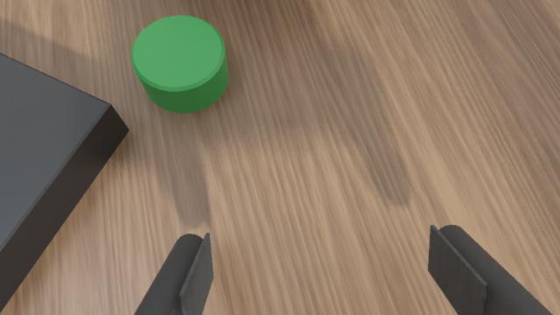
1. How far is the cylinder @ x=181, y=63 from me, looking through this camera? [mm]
Maybe 160 millimeters.
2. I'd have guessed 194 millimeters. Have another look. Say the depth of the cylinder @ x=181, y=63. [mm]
Estimated at 160 millimeters.
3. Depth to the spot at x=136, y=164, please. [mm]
The spot at x=136, y=164 sits about 164 millimeters away.
